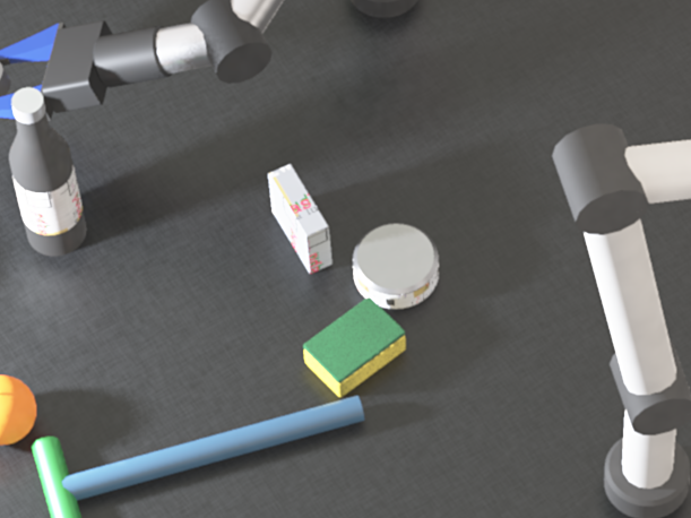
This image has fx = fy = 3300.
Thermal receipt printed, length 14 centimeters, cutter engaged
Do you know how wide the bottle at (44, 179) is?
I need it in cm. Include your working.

Distance ≈ 322.7 cm
Endpoints: (14, 178), (72, 164)
Apparent size = √((72 − 14)² + (178 − 164)²) = 60 px
Physical size = distance × apparent size ÷ focal length = 322.7 × 60 ÷ 3300 = 5.9 cm
